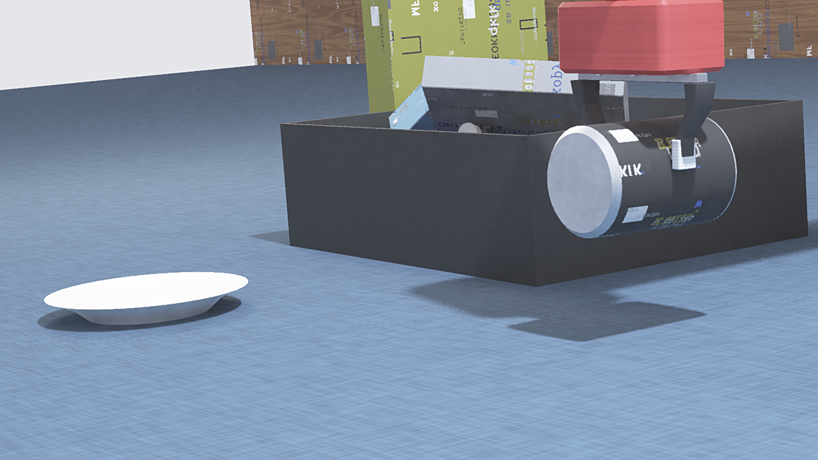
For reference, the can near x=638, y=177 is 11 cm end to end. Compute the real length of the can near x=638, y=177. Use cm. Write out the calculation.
Real span ≈ 11.0 cm (given)
No estimate is needed, so the answer is 11.0 cm.
